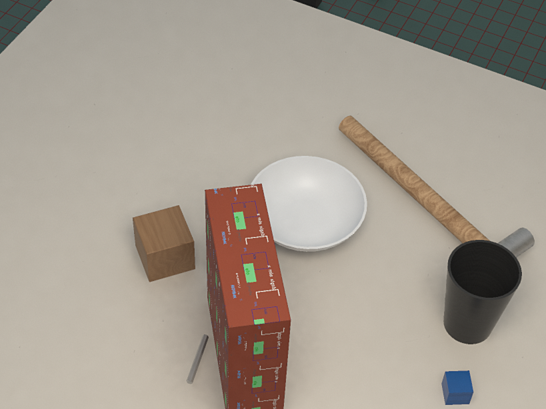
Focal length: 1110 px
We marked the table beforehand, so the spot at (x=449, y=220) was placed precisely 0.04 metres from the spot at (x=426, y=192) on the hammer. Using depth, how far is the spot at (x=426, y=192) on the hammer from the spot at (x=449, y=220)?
0.04 metres

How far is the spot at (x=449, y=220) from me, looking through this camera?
1.12 metres

